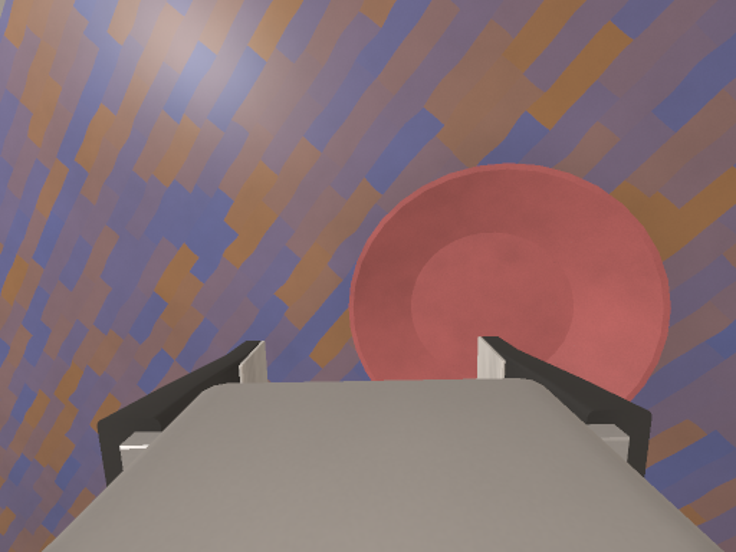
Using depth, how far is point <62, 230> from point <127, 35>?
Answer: 166 mm
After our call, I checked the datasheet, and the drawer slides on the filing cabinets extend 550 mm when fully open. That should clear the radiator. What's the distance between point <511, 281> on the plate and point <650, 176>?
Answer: 88 mm
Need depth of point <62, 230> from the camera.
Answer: 275 mm
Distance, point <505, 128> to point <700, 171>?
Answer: 99 mm
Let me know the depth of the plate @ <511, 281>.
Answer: 196 mm
